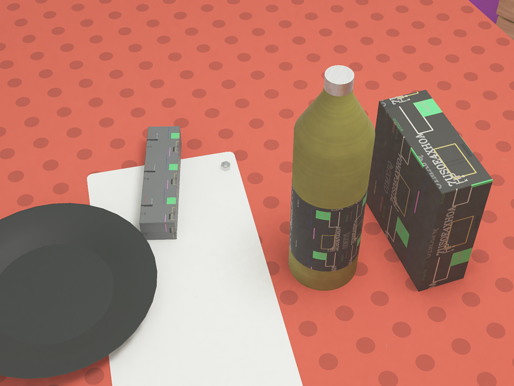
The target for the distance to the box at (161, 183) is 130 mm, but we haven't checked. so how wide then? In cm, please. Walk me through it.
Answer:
Depth ≈ 111.3 cm
Edge pixels: (143, 182), (179, 183)
Apparent span = √((179 − 143)² + (183 − 182)²) = 36 px
Focal length ≈ 830 px
Real span = depth × apparent span ÷ focal length = 111.3 × 36 ÷ 830 = 4.8 cm
